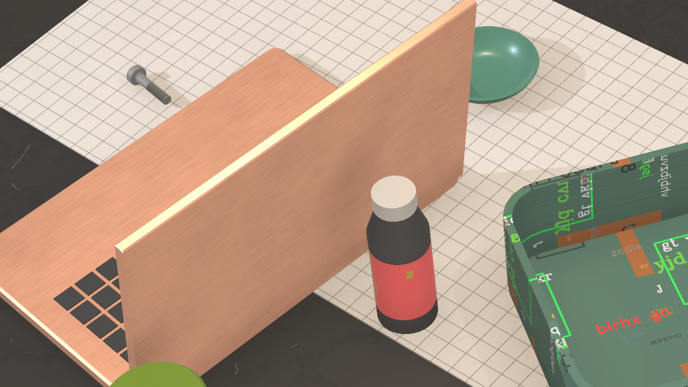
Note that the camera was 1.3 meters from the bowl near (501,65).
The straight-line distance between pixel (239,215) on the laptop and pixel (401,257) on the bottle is 0.1 meters.
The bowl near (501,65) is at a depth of 1.3 meters.
